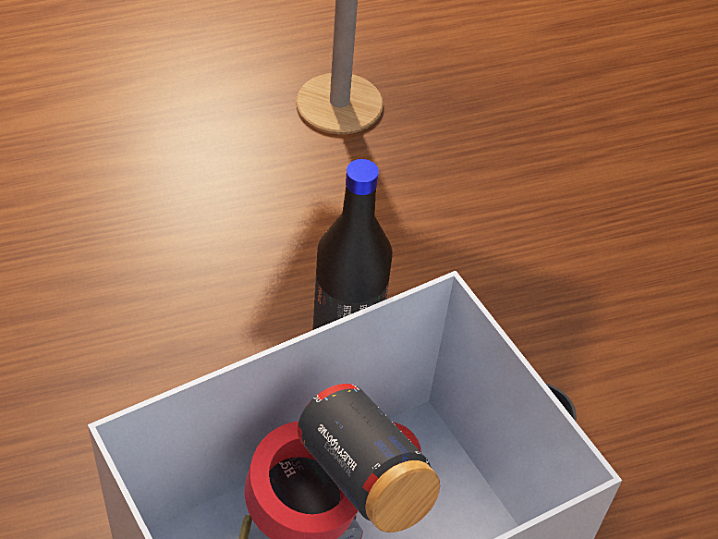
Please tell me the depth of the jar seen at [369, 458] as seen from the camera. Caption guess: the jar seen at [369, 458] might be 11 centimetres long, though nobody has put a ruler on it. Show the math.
Real size ≈ 14.4 cm
Opposite edges: (311, 399), (422, 517)
Size in the image = √((422 − 311)² + (517 − 399)²) = 162 px
Focal length ≈ 1190 px
Distance = focal length × real size / size in the image = 1190 × 14.4 / 162 = 105.8 cm
